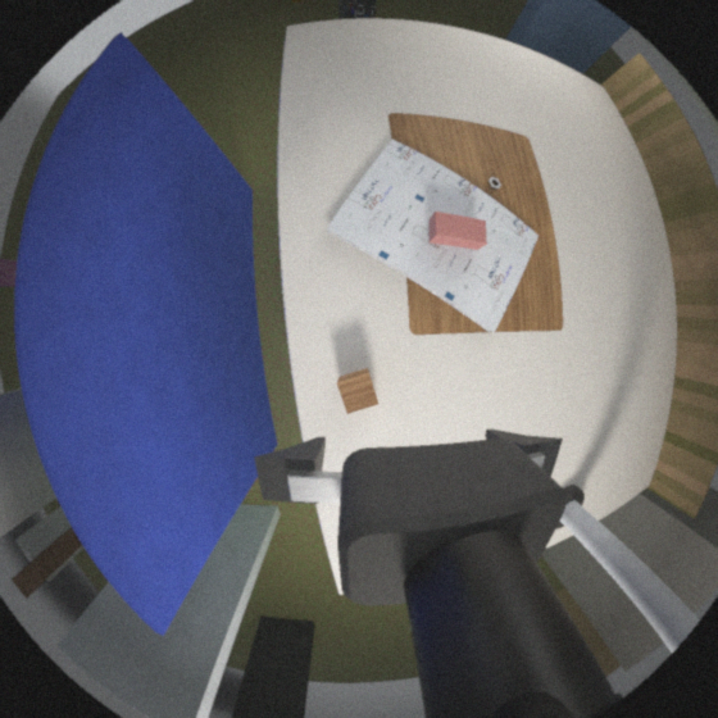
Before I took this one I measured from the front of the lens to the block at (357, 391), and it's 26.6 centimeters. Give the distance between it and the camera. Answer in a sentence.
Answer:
It's 26.6 centimeters away.
